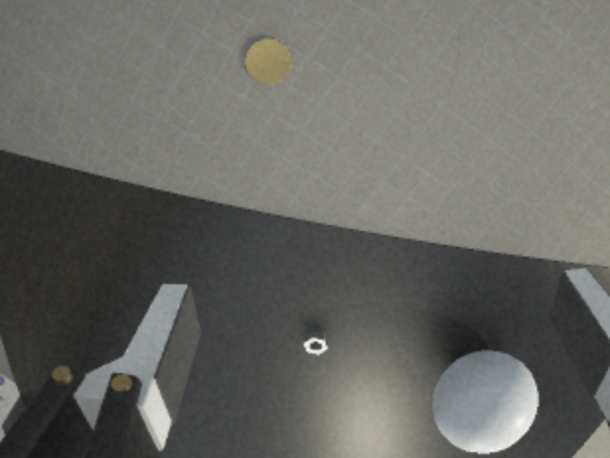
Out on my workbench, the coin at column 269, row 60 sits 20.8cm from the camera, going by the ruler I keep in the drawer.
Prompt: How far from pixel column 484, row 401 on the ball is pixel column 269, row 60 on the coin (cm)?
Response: I get 21.6 cm.

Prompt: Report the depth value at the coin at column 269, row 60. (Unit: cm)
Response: 20.8 cm, going by the figure you gave.

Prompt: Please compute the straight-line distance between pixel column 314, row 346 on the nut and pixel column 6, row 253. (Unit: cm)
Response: It comes to 21.5 cm.

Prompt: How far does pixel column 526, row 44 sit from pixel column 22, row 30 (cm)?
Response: Straight line: 26 cm.

